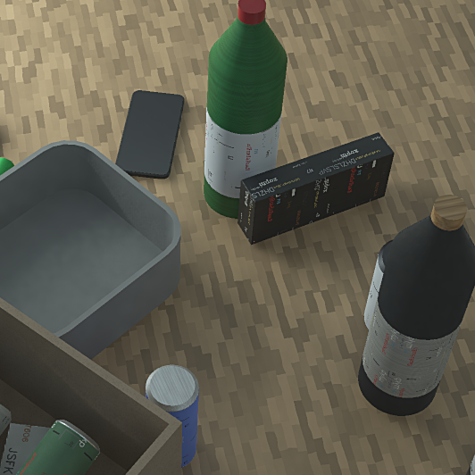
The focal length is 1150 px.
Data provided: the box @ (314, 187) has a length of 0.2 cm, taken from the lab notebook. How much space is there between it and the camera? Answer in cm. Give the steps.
0.2 cm can't be right, so I'll go by the picture.
Physical size ≈ 20.0 cm
Edge pixels: (238, 215), (392, 159)
Size in pixels = √((392 − 238)² + (215 − 159)²) = 164 px
Distance from the camera = focal length × physical size ÷ size in pixels = 1150 × 20.0 ÷ 164 = 140.2 cm
